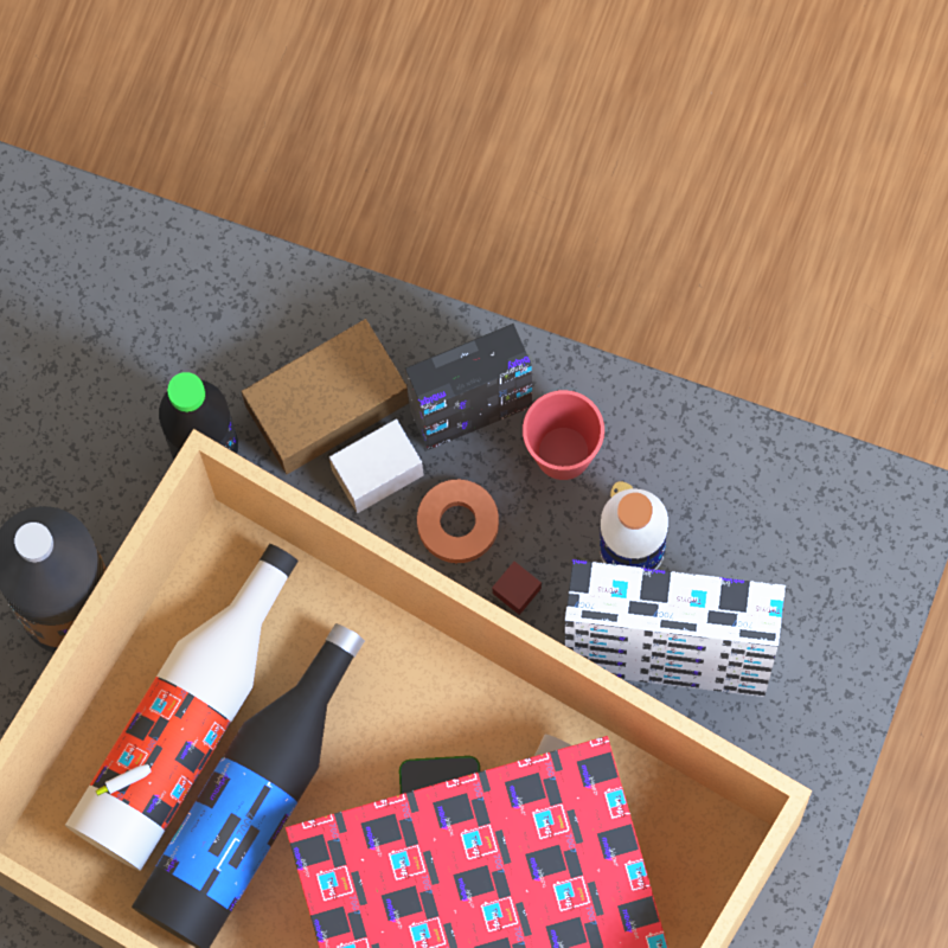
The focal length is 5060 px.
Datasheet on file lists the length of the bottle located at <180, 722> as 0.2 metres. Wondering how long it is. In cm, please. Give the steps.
Actual size = 20.0 cm (given)
So the length is 20.0 cm.
